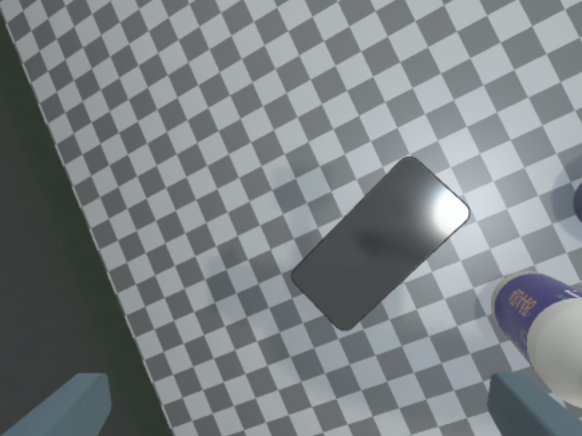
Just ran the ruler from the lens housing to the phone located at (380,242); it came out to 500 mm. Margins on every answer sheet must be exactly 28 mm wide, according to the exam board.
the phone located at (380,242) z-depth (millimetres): 500
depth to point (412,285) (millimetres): 502
